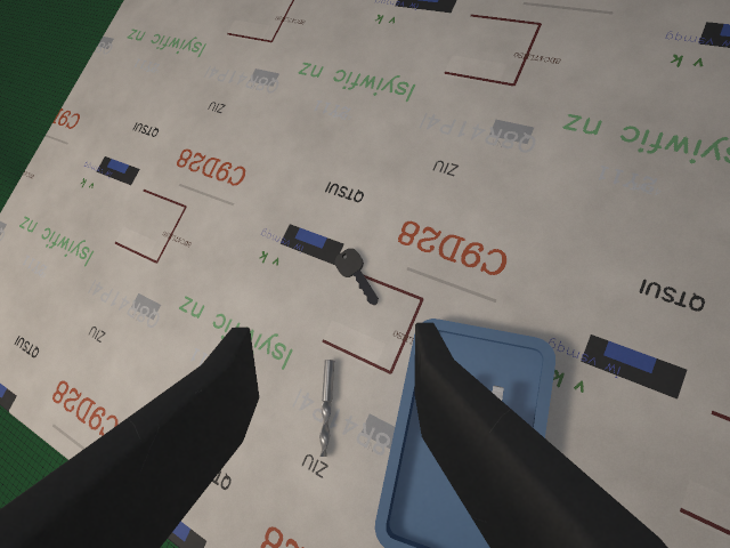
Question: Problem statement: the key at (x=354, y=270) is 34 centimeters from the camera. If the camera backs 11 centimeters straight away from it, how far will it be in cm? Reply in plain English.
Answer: It works out to 45 centimeters.

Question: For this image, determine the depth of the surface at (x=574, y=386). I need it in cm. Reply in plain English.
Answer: 28 centimeters from the camera.

